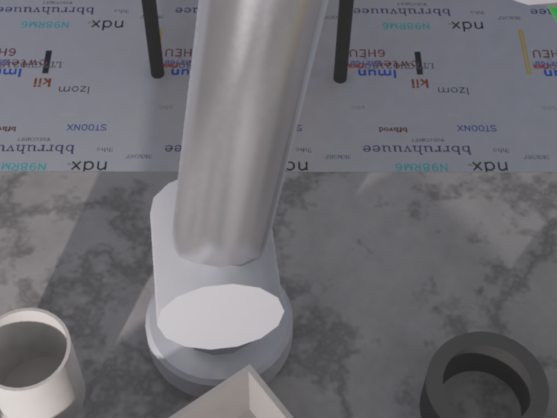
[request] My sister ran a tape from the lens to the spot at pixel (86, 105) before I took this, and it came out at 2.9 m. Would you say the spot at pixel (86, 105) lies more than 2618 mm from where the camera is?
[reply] Yes.
